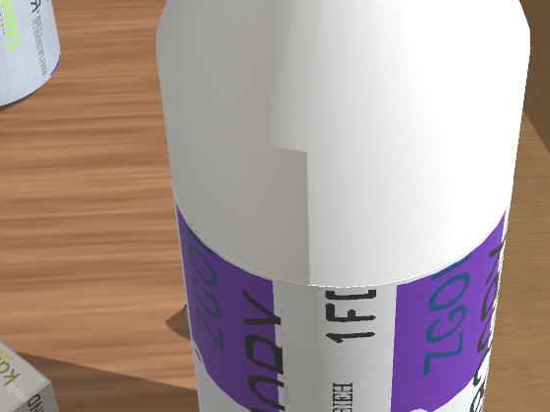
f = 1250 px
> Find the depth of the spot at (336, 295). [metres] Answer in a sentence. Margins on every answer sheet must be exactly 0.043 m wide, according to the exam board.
The distance from the camera to the spot at (336, 295) is 0.252 m.
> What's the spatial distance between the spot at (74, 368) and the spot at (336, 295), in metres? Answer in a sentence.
A straight line from the spot at (74, 368) to the spot at (336, 295) would be 0.199 m long.
